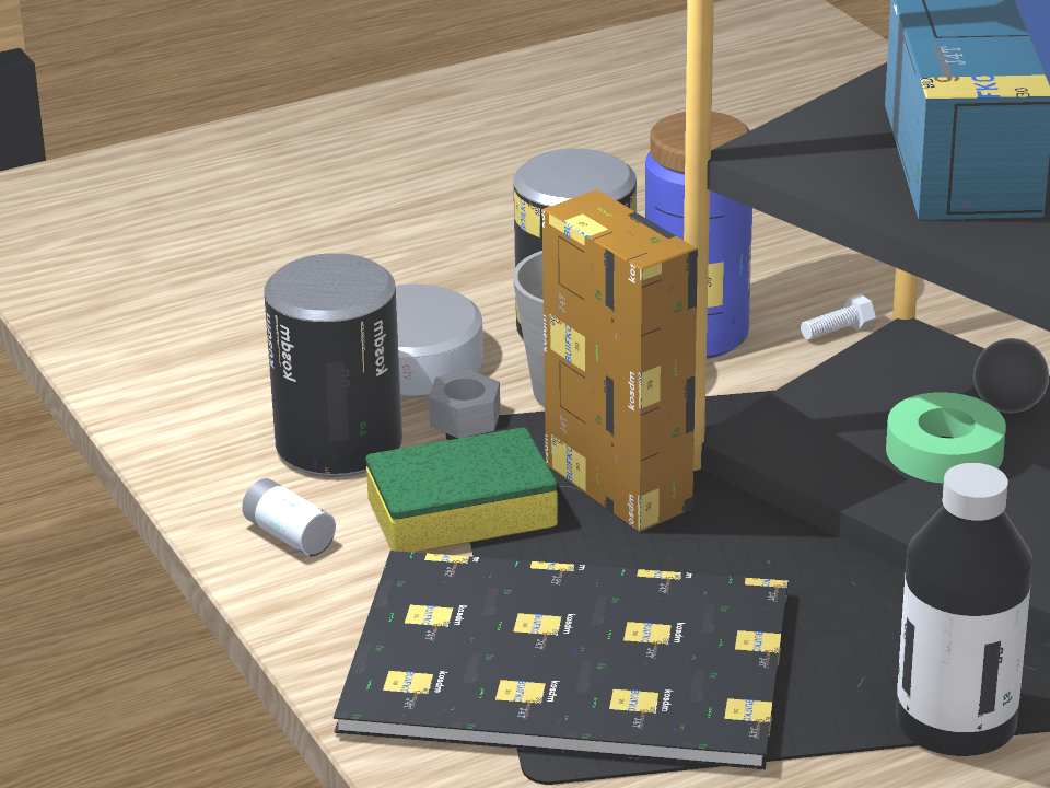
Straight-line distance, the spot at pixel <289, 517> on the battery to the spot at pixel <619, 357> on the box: 0.7 feet.
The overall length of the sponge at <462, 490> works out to 0.3 feet.
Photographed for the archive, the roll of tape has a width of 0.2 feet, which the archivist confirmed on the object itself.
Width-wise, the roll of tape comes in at 0.2 feet.
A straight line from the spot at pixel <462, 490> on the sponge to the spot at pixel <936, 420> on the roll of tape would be 0.9 feet long.
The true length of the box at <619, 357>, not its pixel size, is 0.6 feet.
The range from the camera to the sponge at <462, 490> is 4.8 feet.
